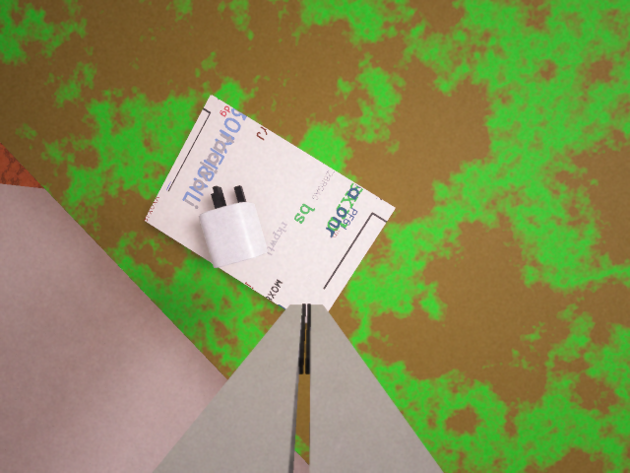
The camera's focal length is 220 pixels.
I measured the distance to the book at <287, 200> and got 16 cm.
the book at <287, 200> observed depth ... 16 cm.
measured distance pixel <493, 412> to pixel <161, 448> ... 45.3 cm.
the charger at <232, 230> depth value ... 13.6 cm.
